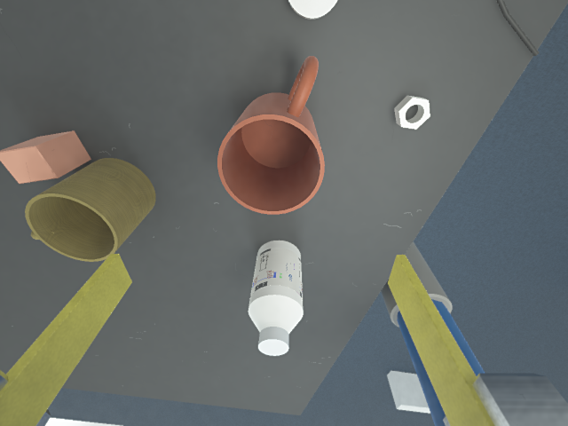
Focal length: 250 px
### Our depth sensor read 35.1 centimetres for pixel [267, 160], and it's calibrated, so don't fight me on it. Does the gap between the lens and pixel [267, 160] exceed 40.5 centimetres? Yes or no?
no

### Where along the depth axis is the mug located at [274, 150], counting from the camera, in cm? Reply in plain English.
The z-distance from the camera to the mug located at [274, 150] is 34.3 centimetres.

